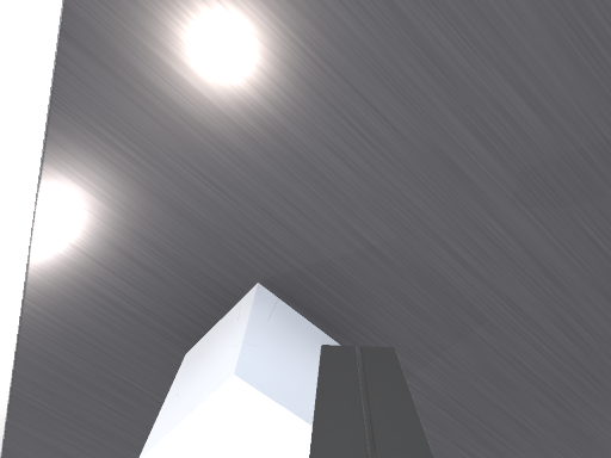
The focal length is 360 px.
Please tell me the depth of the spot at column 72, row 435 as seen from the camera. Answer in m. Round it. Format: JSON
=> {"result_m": 0.18}
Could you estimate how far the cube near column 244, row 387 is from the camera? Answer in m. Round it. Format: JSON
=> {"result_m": 0.1}
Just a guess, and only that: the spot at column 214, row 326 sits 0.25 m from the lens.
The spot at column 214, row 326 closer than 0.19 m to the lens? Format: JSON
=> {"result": true}
